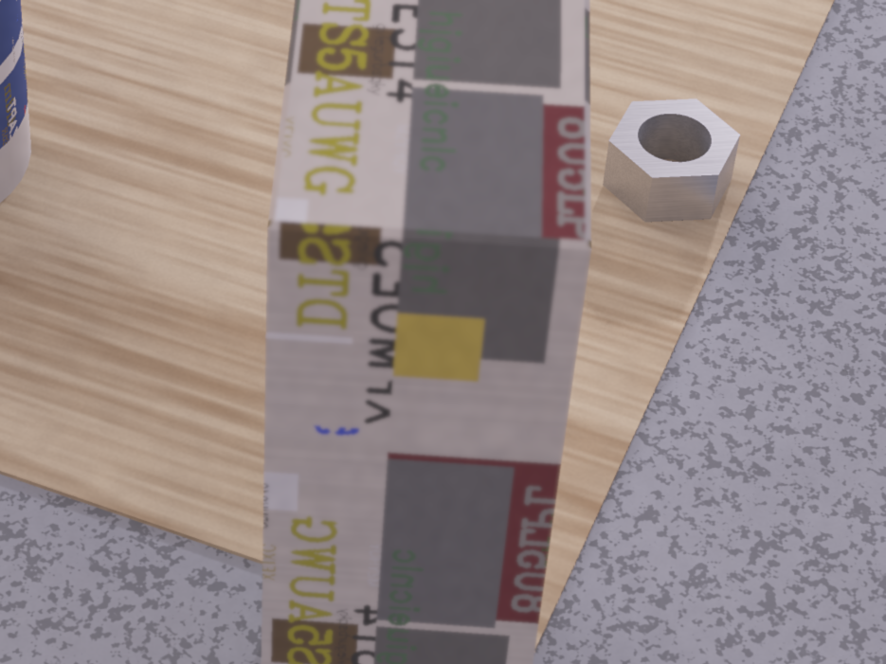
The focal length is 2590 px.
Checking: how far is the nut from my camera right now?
588 millimeters.
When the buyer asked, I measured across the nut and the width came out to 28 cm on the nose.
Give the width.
That 28 cm doesn't fit this picture. I'd estimate 28 millimeters.
